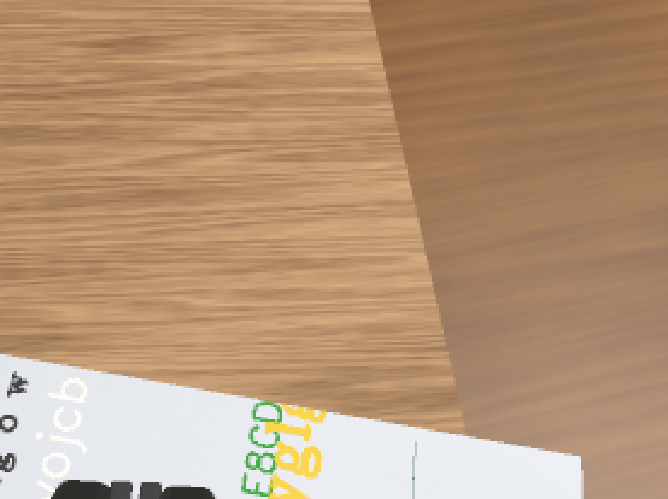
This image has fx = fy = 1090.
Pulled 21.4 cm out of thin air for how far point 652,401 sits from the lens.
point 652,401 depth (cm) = 31.2
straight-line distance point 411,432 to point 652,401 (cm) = 7.8
